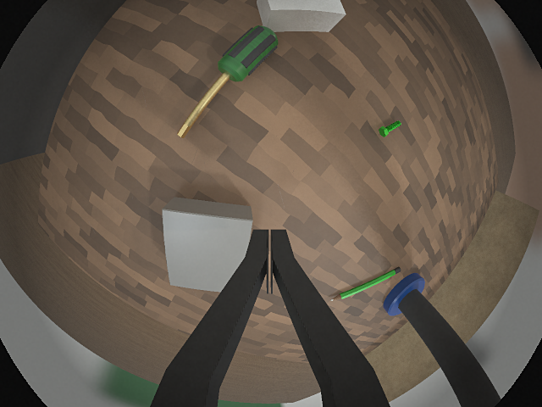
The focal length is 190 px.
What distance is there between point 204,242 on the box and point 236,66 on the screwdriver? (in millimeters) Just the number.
128

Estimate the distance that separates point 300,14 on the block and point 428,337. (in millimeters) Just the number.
396

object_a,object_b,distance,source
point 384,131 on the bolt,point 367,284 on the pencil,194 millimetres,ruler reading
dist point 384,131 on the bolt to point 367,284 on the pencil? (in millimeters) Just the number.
194

